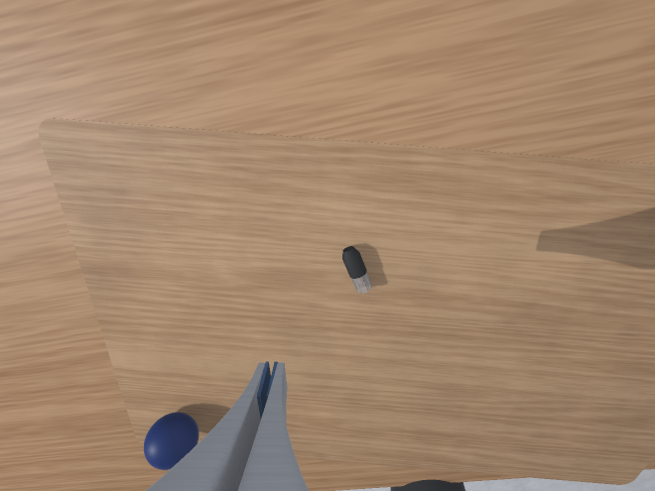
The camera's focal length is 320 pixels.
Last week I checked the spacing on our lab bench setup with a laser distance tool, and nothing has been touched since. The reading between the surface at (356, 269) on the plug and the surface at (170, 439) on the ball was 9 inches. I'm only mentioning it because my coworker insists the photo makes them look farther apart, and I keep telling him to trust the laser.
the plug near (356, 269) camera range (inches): 9
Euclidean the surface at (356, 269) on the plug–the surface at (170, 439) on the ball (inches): 9
